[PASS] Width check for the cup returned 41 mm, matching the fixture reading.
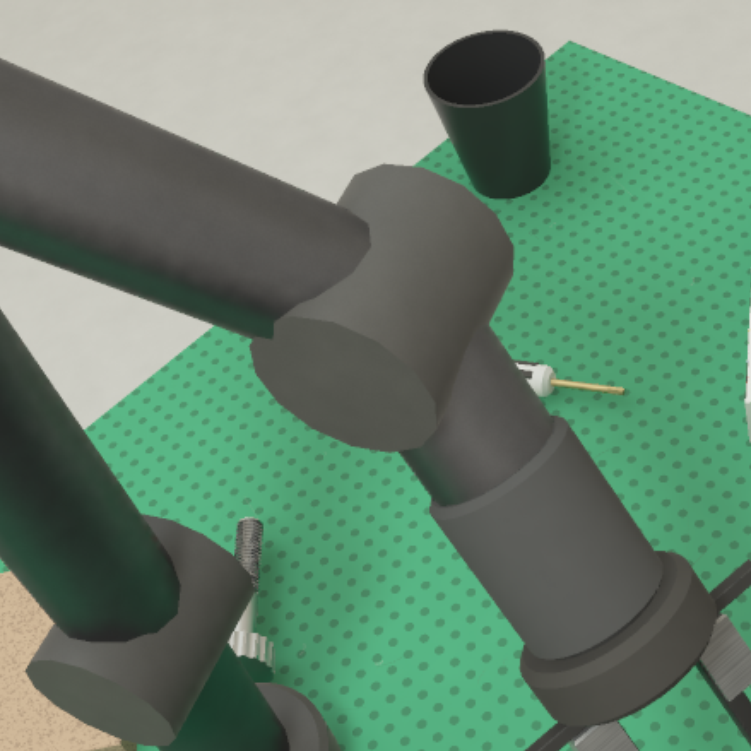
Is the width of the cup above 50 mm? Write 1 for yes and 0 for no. 0
